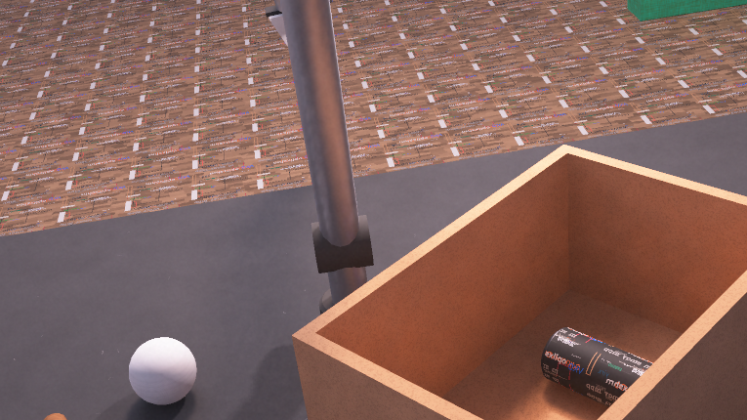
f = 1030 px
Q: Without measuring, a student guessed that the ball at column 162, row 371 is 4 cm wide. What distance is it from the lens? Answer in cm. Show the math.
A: Physical span ≈ 6.4 cm
Endpoints: (129, 371), (195, 371)
Span in the image = 195 - 129 = 66 px
Depth = focal length × physical span / span in the image = 1030 × 6.4 / 66 = 99.9 cm
